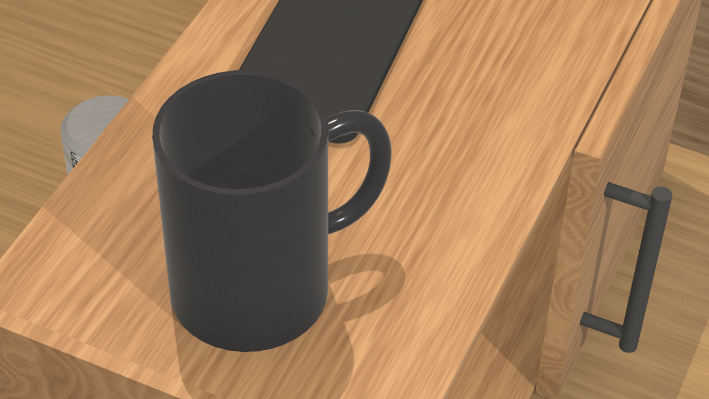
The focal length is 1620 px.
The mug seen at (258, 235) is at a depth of 677 mm.
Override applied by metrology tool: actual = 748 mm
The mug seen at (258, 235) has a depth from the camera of 748 mm.
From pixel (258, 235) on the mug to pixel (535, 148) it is 223 mm.
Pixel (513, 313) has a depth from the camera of 1121 mm.
